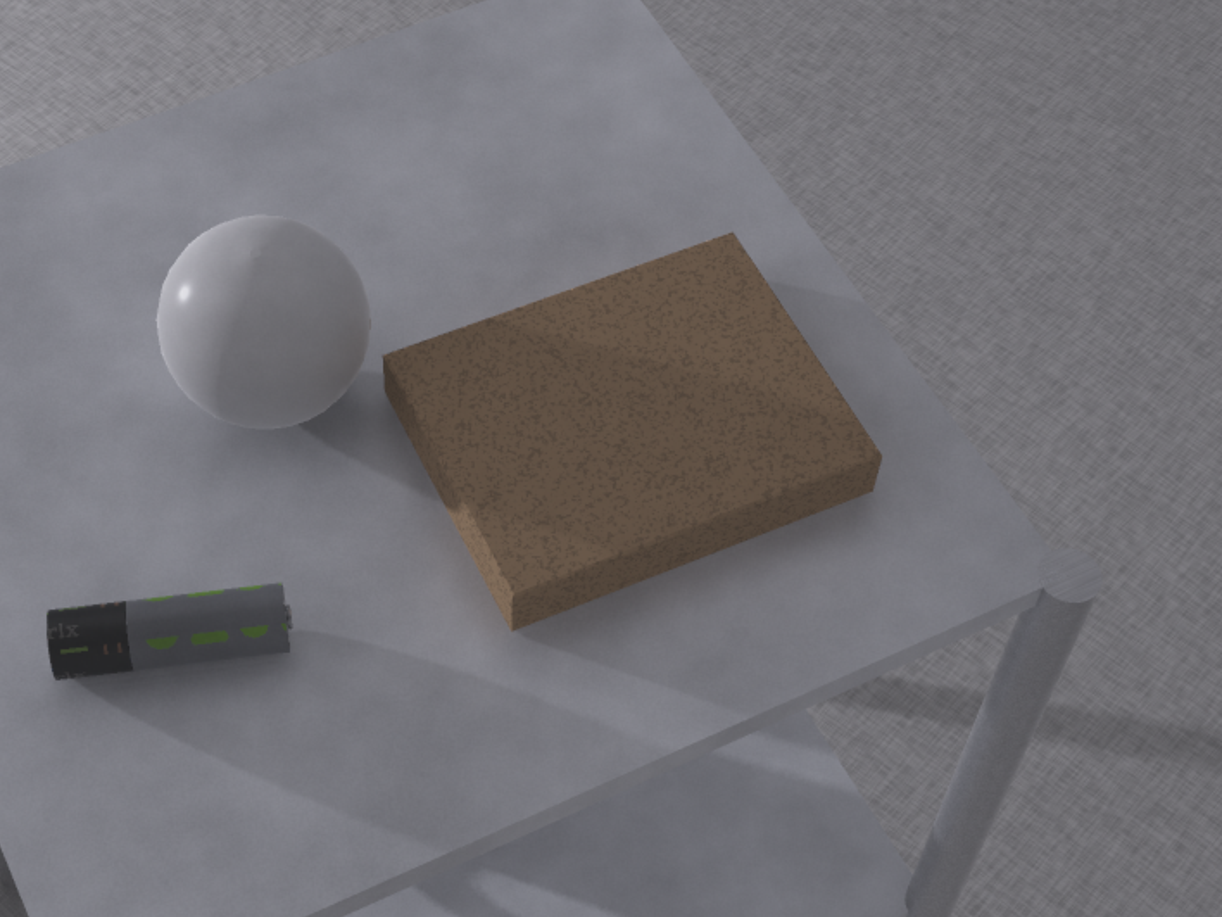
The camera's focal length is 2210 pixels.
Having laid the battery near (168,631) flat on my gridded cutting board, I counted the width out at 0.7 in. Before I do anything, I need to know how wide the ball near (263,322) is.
roughly 2.2 in
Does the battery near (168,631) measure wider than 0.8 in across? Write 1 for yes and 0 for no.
0
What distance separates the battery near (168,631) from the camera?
roughly 22.3 in
